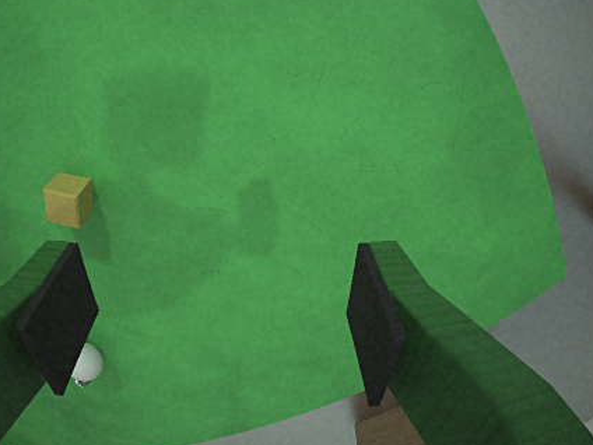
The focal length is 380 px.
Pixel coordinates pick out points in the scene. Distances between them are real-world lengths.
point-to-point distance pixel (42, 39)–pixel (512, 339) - 77 inches.
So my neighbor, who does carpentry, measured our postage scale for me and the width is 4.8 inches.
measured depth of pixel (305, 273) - 8.7 inches.
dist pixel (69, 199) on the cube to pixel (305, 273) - 5.3 inches.
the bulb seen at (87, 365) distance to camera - 9.2 inches.
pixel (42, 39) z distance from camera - 5.3 inches.
